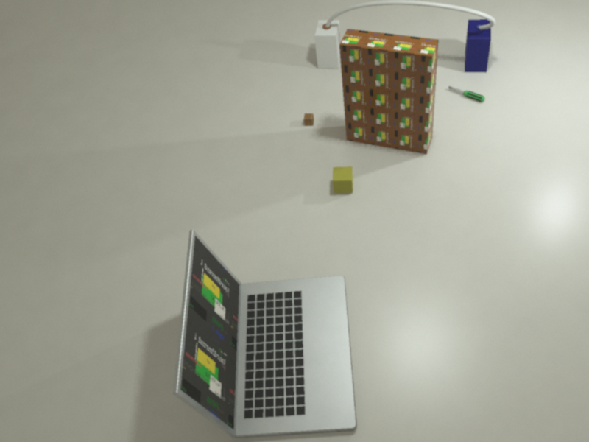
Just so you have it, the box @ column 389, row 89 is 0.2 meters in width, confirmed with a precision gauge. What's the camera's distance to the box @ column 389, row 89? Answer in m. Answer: Depth: 1.4 meters.
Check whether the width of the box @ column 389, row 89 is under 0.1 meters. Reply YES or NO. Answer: NO
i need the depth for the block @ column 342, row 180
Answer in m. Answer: That's 1.5 meters.
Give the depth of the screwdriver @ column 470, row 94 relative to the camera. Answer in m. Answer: It's 1.6 meters away.
